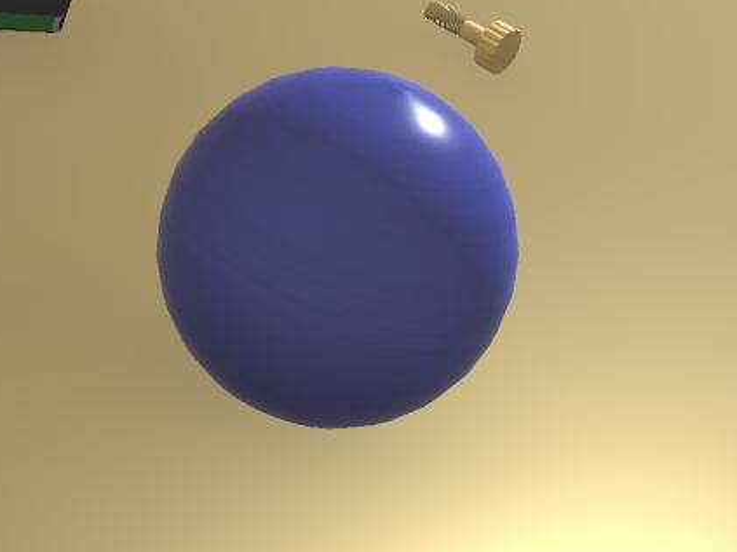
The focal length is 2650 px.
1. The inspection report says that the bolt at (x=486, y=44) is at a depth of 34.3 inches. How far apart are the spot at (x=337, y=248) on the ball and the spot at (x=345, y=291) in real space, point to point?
0.4 inches
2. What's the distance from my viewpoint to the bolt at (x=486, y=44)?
34.3 inches
